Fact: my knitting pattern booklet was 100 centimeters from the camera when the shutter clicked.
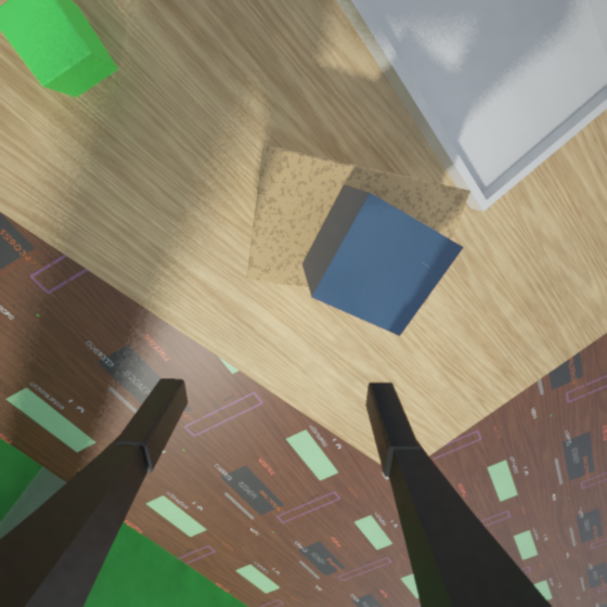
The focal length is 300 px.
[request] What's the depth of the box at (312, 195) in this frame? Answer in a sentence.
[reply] The camera is separated from the box at (312, 195) by 13.4 centimeters.
